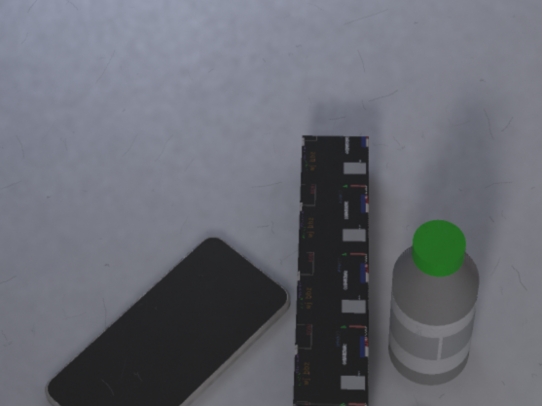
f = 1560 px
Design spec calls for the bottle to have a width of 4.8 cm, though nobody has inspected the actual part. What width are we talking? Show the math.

Depth ≈ 90.7 cm
Edge pixels: (391, 298), (475, 306)
Apparent span = sqrt((475 - 391)^2 + (306 - 298)^2) = 84 px
True span = depth * apparent span / focal length = 90.7 * 84 / 1560 = 4.9 cm
